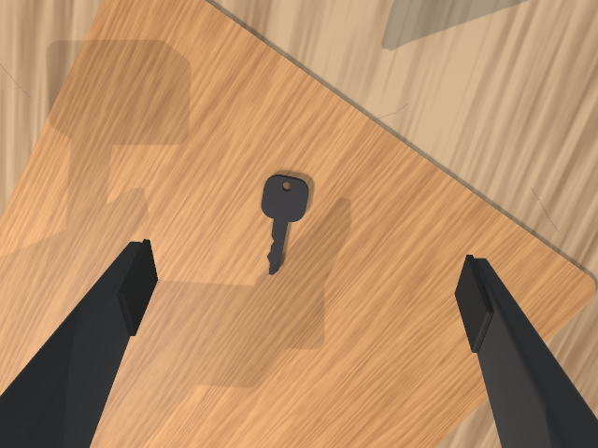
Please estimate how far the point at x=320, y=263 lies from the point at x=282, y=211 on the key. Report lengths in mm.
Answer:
30
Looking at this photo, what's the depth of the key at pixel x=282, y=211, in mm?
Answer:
201
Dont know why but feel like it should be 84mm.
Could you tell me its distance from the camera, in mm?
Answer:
201
